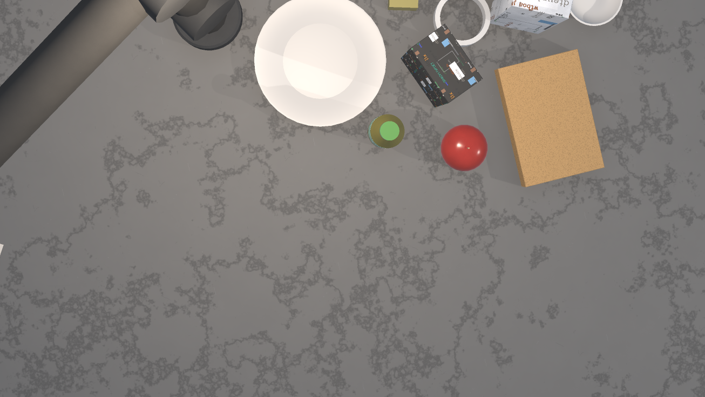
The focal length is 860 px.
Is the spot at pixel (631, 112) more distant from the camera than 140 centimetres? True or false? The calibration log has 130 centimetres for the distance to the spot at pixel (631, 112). false
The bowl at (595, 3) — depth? roughly 128 centimetres
